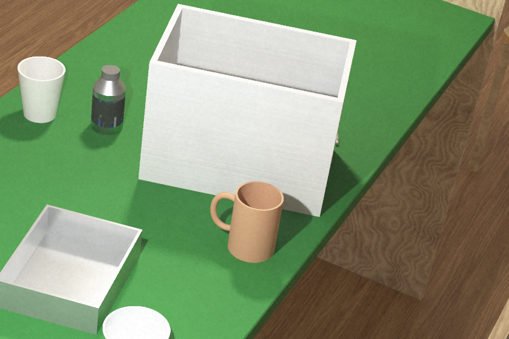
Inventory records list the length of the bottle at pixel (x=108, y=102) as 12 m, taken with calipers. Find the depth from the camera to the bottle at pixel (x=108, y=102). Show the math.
12 m can't be right, so I'll go by the picture.
True size ≈ 12.0 cm
Edge pixels: (106, 134), (110, 65)
Apparent size = sqrt((110 - 106)^2 + (134 - 65)^2) = 69 px
Focal length ≈ 1240 px
Depth = focal length * true size / apparent size = 1240 * 12.0 / 69 = 215.7 cm
